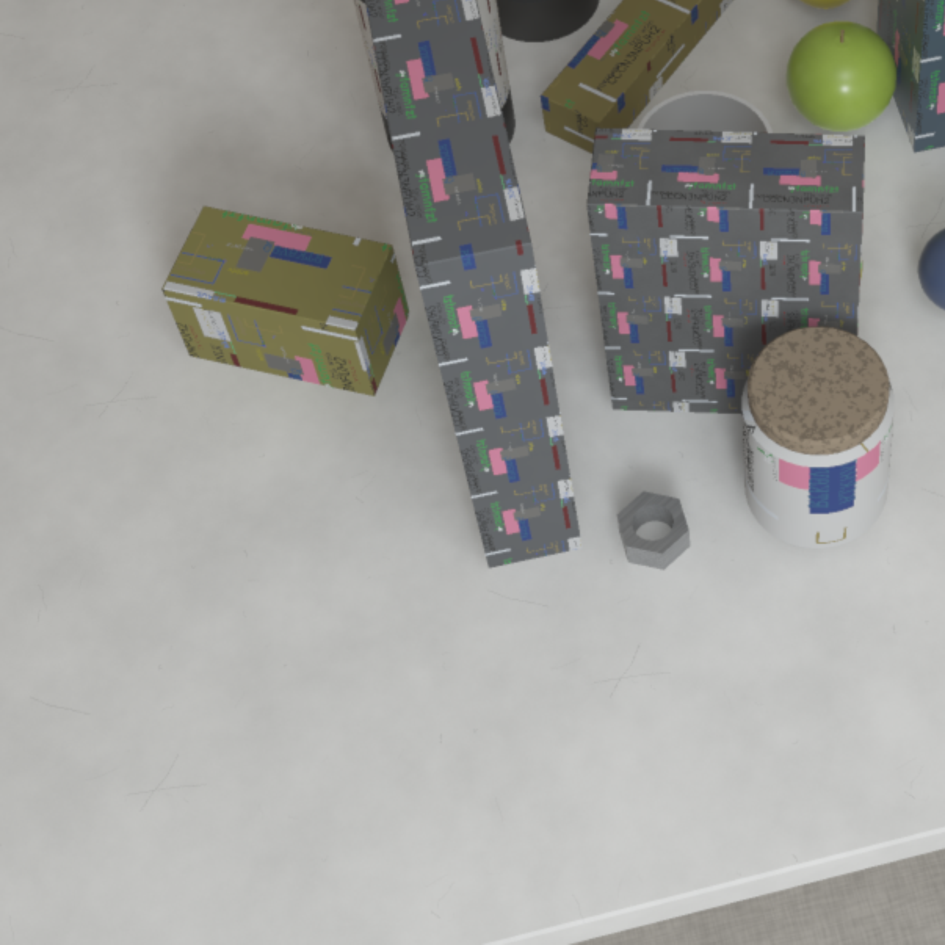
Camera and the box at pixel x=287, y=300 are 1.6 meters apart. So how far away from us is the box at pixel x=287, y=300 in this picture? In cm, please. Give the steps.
Distance from the camera: about 160.0 cm, as given
There's nothing to calculate: the depth is 160.0 cm.
